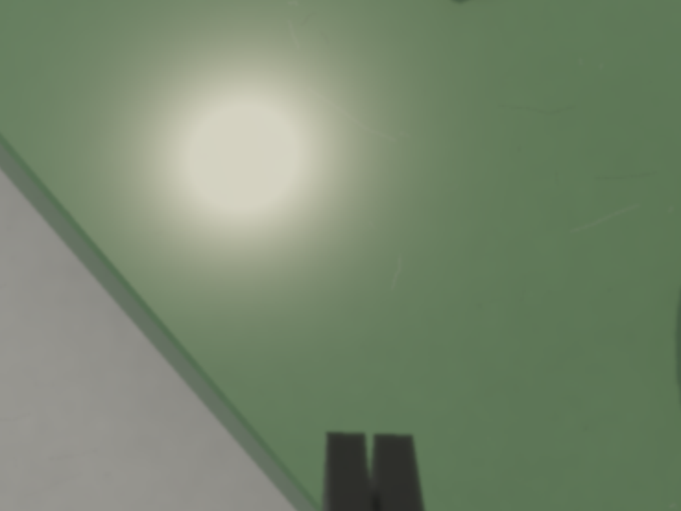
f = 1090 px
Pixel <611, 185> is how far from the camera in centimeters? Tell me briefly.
Depth: 46.9 cm.
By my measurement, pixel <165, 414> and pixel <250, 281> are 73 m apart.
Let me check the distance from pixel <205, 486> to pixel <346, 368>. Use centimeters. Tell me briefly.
That's roughly 74.1 cm.
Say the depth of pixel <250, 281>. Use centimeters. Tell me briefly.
The depth is 39.6 cm.
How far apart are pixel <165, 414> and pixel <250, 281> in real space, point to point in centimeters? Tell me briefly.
73 m can't be right. It looks like about 73.4 cm.
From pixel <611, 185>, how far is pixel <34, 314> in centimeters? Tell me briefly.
The distance is about 72.2 cm.
